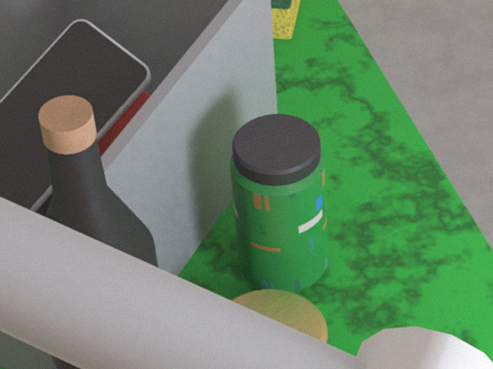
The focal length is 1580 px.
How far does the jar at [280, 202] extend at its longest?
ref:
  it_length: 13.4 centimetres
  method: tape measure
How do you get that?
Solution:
True size ≈ 13.4 cm (your figure)
No estimate is needed, so the answer is 13.4 cm.
